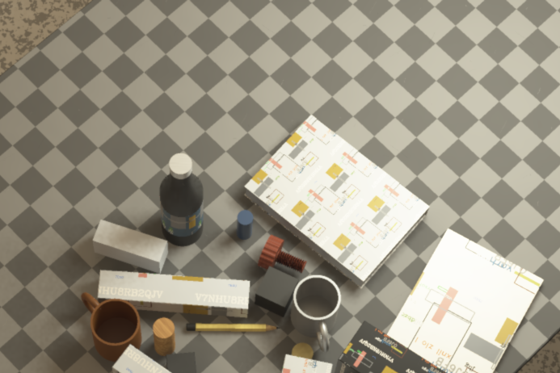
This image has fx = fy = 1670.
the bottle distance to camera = 2.3 metres.
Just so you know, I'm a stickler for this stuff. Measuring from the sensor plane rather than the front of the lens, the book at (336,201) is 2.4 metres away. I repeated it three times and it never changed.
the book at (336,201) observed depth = 2.4 metres.
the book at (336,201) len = 0.2 metres.
